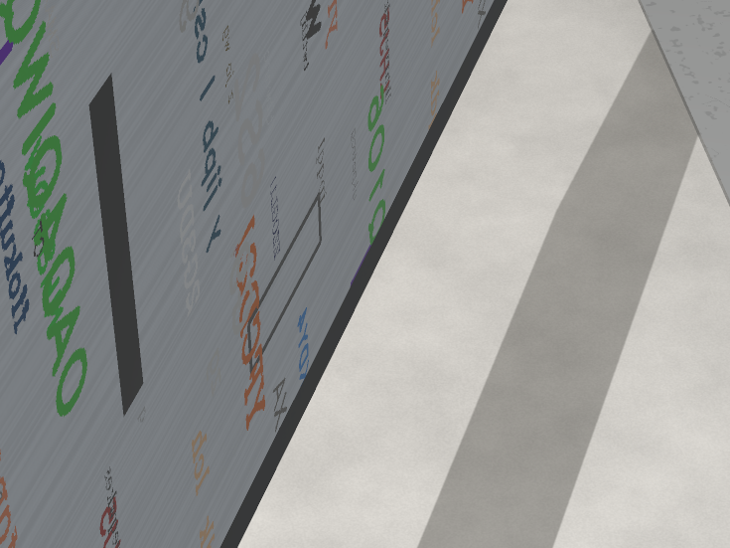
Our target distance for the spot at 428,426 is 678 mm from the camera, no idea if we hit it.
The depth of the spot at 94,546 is 423 mm.
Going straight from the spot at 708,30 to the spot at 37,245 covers 1690 mm.
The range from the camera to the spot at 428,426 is 756 mm.
